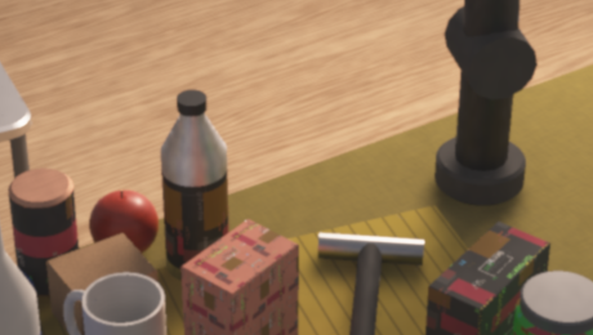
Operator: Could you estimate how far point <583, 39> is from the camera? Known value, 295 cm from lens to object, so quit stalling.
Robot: According to the information above, 295 cm.
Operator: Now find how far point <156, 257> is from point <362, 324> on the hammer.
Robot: I get 20 cm.
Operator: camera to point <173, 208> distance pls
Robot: 129 cm.
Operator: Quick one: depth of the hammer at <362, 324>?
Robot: The depth is 126 cm.
